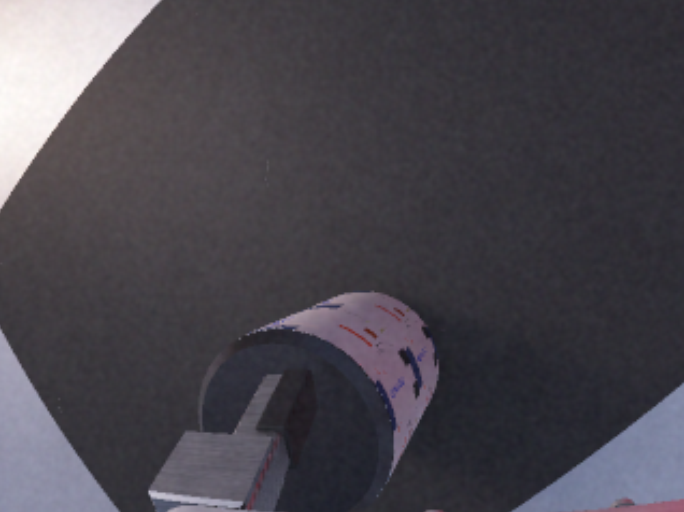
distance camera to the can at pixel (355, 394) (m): 0.18
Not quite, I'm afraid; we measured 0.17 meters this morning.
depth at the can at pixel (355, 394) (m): 0.17
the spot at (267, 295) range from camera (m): 0.29
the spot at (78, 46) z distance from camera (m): 0.33
